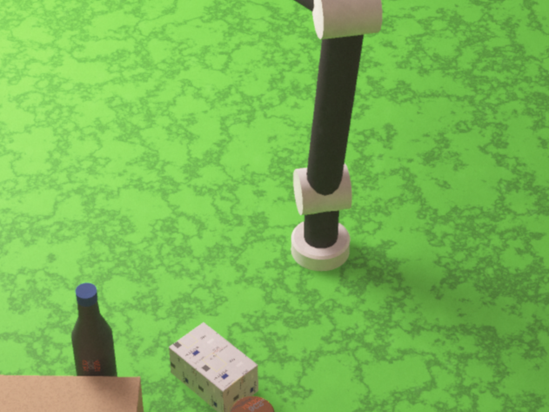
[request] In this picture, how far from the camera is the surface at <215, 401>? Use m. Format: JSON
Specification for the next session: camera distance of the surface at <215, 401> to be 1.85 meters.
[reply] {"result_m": 2.11}
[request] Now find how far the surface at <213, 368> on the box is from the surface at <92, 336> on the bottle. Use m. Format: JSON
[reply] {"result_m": 0.2}
